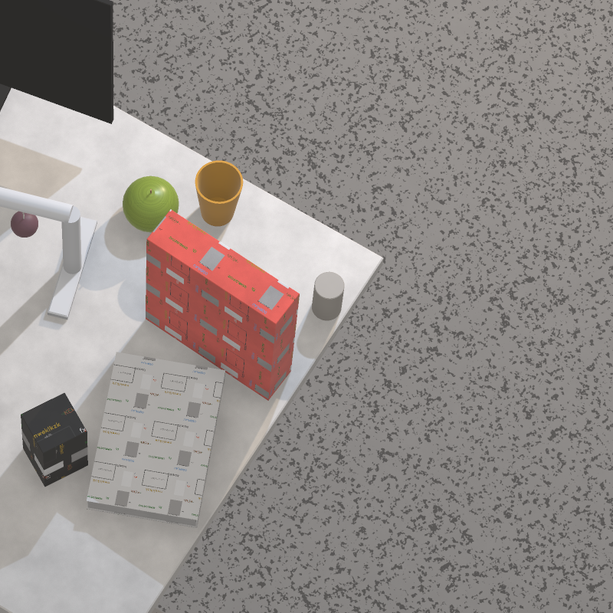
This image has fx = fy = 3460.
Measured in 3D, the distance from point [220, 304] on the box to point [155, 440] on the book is 0.8 feet.
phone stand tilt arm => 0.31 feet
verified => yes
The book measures 0.5 feet across.
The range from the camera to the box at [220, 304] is 15.6 feet.
